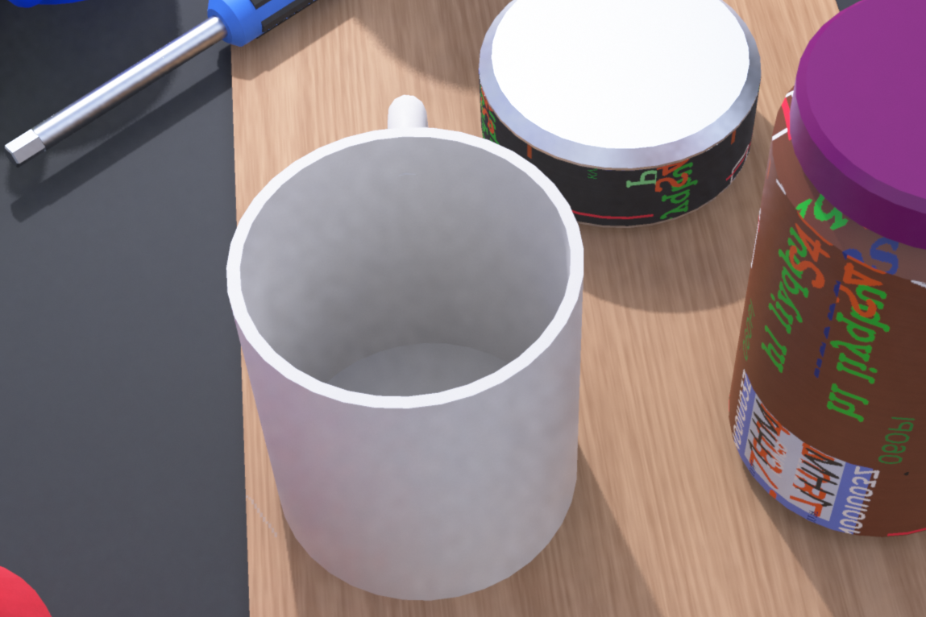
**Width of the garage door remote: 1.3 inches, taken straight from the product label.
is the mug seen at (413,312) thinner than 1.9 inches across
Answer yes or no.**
No

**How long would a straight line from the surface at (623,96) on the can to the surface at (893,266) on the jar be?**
Between the surface at (623,96) on the can and the surface at (893,266) on the jar, the distance is 6.2 inches.

